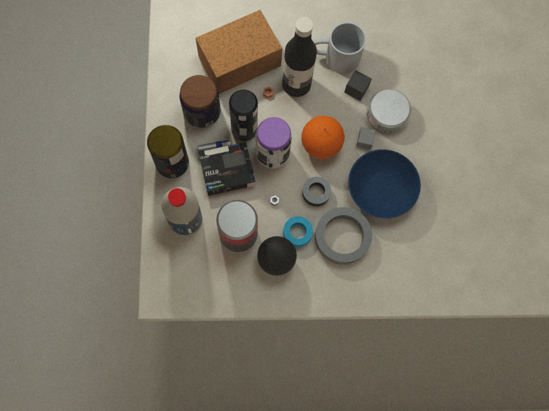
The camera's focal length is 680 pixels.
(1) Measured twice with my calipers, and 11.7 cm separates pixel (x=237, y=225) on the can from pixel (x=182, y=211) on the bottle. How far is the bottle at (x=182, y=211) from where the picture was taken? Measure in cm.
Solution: 138.2 cm
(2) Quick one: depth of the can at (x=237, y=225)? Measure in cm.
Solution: 140.5 cm
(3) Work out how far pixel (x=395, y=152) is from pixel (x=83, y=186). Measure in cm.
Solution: 125.1 cm
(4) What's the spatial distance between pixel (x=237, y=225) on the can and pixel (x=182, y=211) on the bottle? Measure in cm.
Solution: 11.7 cm
